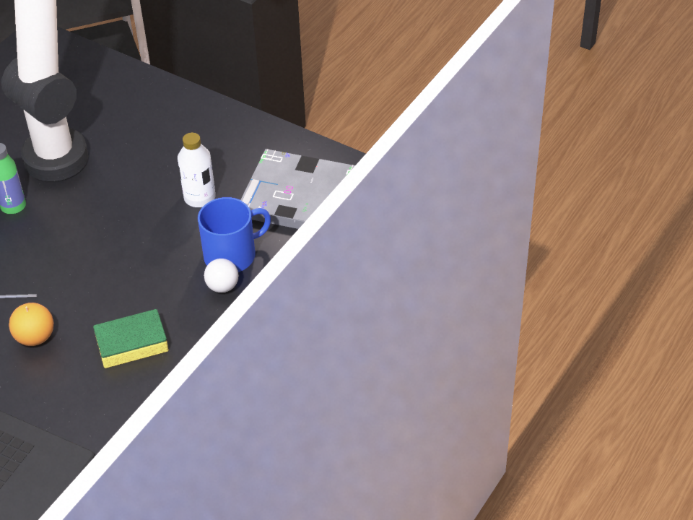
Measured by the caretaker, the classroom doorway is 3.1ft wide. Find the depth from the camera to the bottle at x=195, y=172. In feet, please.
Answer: Around 7.8ft
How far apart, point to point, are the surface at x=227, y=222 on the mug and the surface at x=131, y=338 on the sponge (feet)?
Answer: Around 0.9ft
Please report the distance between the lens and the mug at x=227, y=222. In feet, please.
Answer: Around 7.8ft
